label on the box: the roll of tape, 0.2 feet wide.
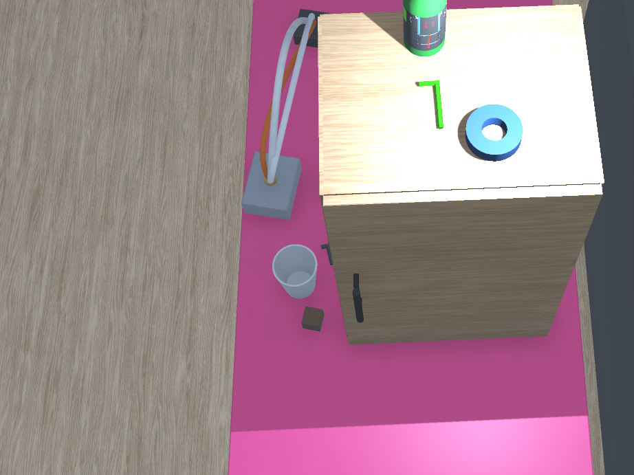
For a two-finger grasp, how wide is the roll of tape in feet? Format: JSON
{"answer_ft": 0.2}
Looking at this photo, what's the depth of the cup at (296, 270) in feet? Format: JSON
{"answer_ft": 5.5}
